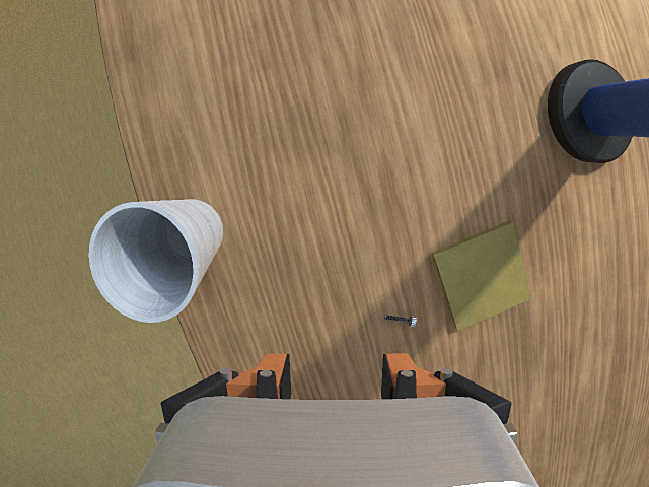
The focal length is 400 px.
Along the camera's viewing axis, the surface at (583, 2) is 10.4 inches out.
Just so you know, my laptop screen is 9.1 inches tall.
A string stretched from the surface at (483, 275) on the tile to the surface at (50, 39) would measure 60.1 inches.
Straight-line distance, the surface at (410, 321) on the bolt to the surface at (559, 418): 8.9 inches.
